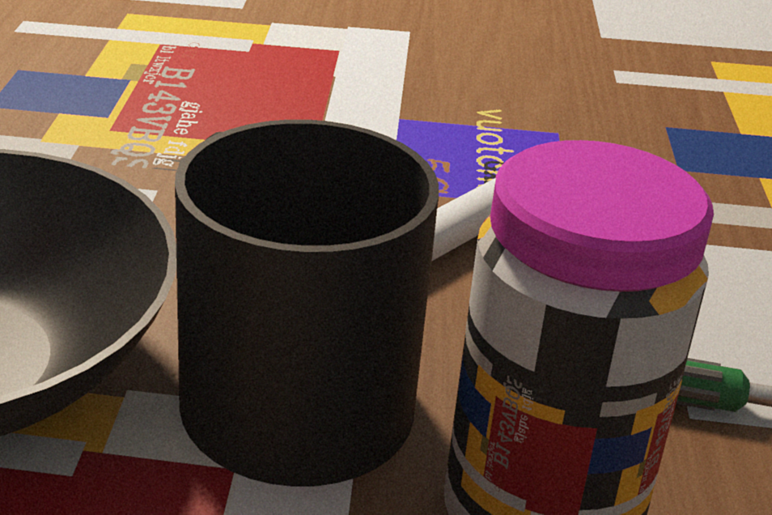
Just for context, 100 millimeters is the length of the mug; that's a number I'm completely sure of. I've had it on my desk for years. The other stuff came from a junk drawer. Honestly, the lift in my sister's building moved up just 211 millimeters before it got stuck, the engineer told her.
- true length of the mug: 100 millimeters.
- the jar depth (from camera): 245 millimeters.
